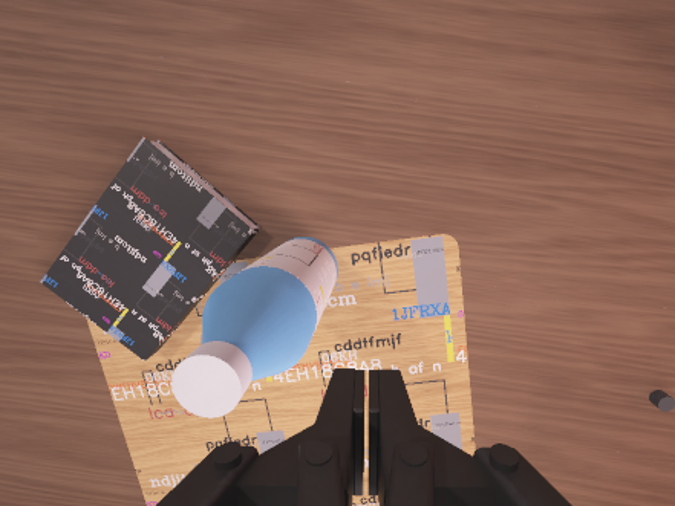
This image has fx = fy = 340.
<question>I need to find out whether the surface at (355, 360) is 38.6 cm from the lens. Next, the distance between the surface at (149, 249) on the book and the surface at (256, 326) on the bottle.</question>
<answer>21.4 cm</answer>
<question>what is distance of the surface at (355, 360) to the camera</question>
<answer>36.4 cm</answer>
